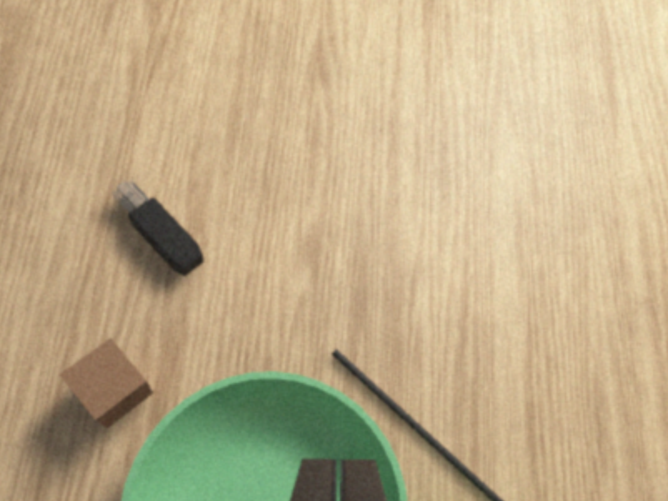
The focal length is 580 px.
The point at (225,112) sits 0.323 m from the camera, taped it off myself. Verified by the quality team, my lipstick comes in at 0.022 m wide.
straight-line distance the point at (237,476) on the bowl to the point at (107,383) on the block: 0.066 m.
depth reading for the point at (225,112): 0.323 m.
